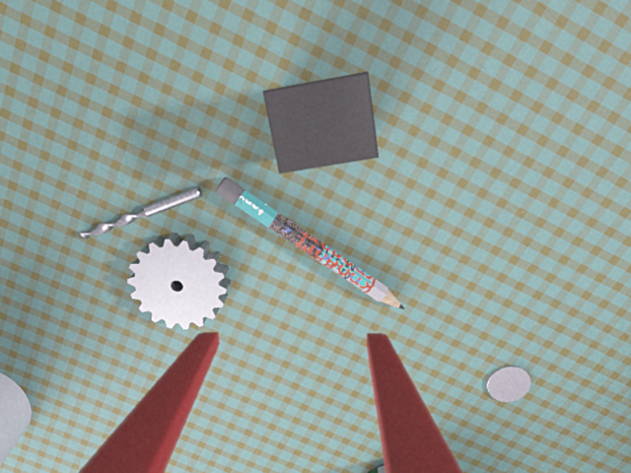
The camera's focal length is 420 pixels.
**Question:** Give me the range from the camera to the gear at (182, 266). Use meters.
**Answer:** approximately 0.228 m

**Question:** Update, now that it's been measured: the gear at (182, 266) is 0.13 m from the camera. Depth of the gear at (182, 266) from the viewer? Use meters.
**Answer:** 0.13 m

